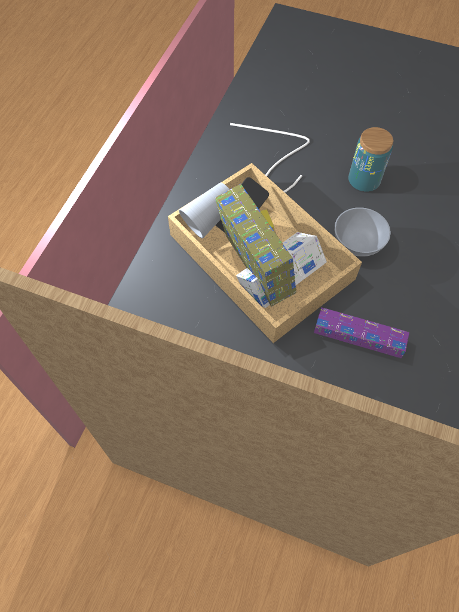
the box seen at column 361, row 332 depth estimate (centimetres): 125
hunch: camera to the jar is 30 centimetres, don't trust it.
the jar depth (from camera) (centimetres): 137
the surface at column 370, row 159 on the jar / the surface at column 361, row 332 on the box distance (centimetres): 43
